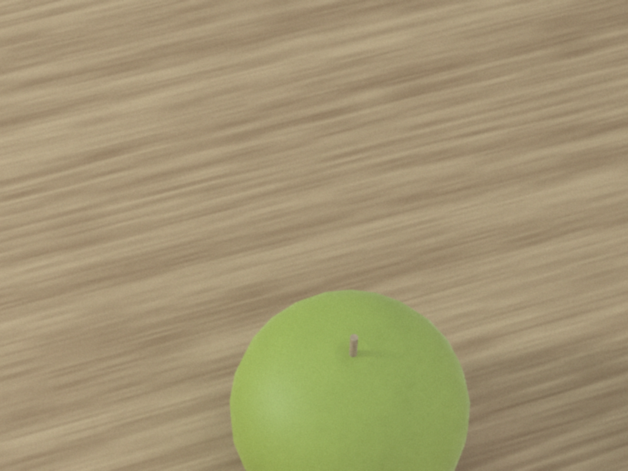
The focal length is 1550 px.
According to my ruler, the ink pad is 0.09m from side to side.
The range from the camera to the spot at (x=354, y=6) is 0.68m.
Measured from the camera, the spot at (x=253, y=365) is 0.5m away.
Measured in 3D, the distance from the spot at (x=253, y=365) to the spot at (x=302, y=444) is 0.03m.
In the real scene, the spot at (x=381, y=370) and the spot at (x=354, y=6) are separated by 0.23m, point to point.
